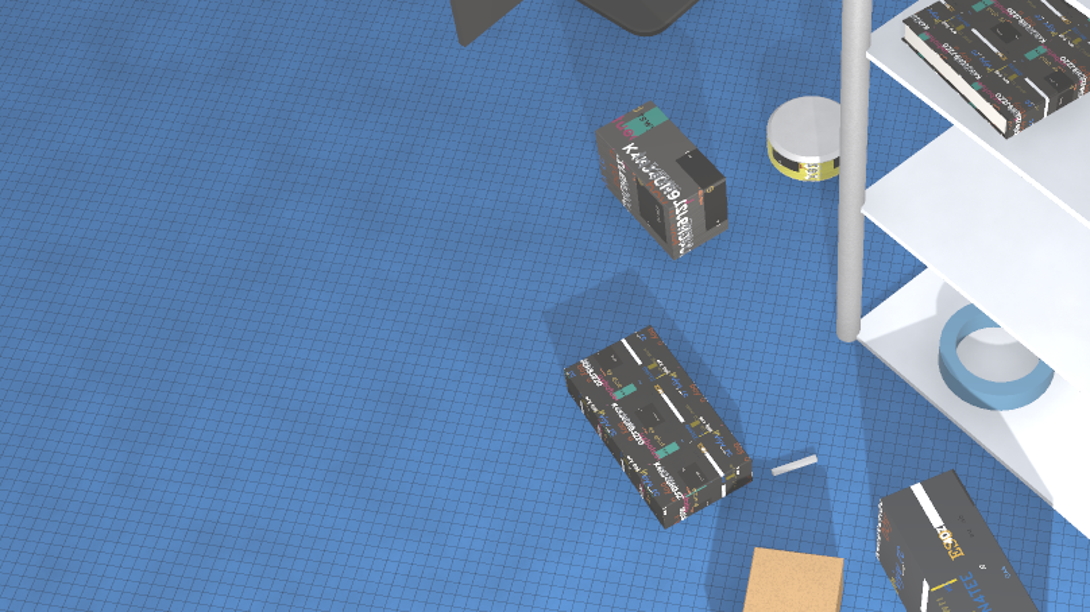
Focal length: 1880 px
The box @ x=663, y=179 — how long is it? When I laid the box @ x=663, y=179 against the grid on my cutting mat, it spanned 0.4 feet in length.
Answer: 0.4 feet
